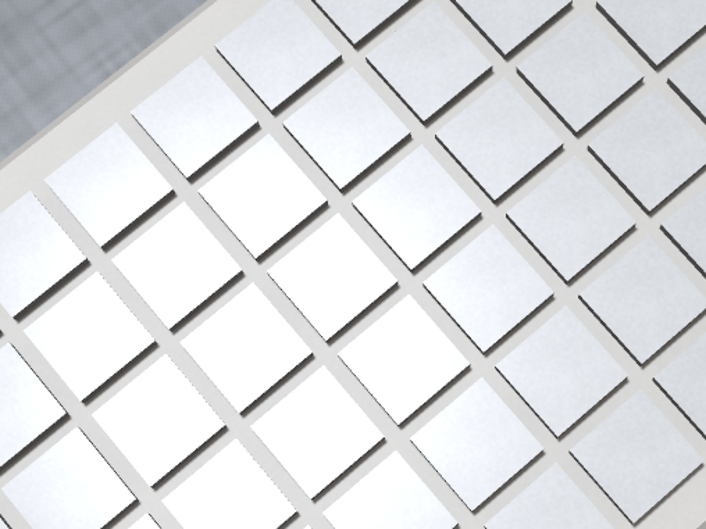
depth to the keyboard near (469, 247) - 29.9 cm
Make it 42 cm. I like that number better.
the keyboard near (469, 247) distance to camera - 29.9 cm
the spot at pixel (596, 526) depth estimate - 28.7 cm
